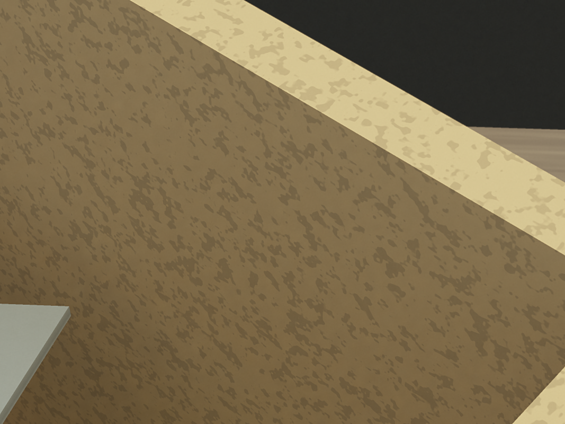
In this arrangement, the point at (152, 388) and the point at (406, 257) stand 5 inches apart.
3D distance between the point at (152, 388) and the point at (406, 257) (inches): 5
